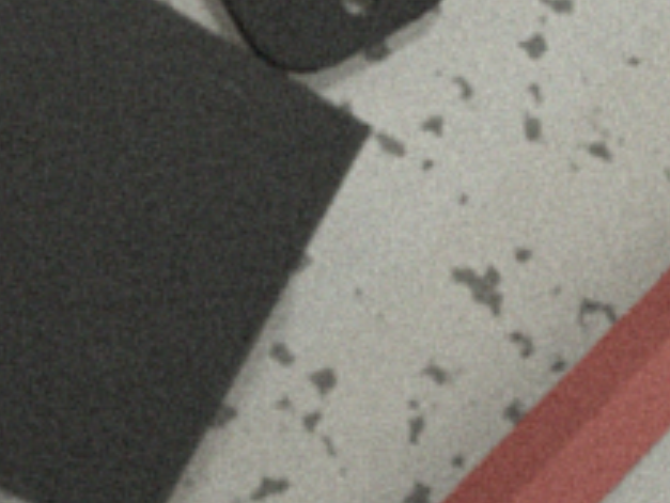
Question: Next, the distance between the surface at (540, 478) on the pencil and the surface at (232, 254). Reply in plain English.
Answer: Looks like 3.6 centimeters.

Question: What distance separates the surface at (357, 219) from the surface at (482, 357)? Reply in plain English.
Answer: About 1.8 centimeters apart.

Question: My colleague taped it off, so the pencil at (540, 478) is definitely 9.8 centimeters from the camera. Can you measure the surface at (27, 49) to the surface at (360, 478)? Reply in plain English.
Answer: It comes to 5.3 centimeters.

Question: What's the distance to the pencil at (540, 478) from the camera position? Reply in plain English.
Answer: It's 9.8 centimeters, as stated.

